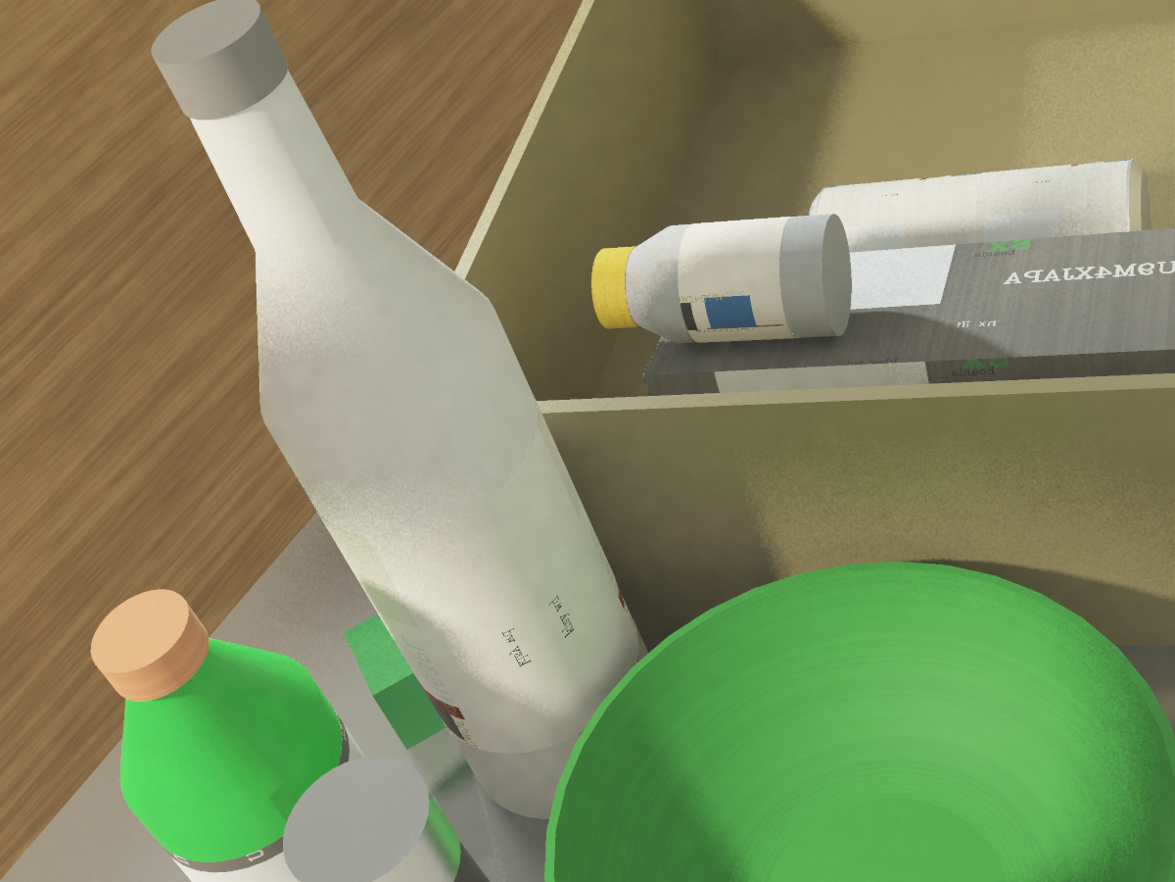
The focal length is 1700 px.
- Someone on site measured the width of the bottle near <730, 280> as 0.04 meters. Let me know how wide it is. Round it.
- 0.04 meters
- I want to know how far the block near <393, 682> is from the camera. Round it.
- 0.59 meters
